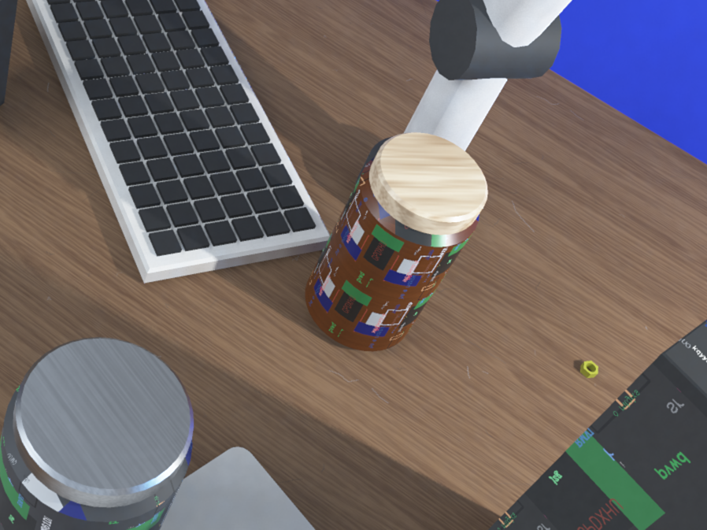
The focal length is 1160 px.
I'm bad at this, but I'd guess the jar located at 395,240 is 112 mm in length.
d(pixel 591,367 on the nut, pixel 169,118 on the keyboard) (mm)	320
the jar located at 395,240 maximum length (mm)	141
